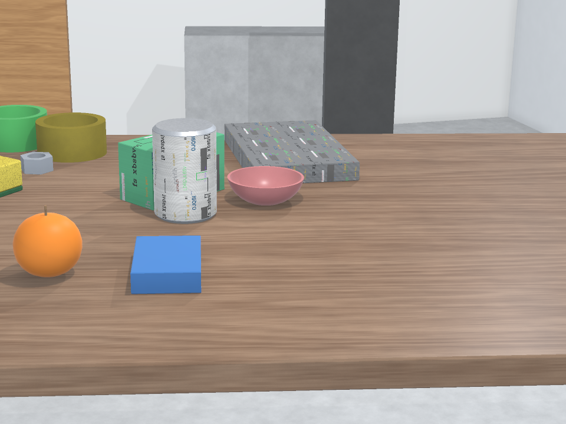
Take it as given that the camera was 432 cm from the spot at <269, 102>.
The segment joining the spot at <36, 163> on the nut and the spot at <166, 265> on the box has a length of 41 cm.
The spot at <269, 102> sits 432 cm from the camera.
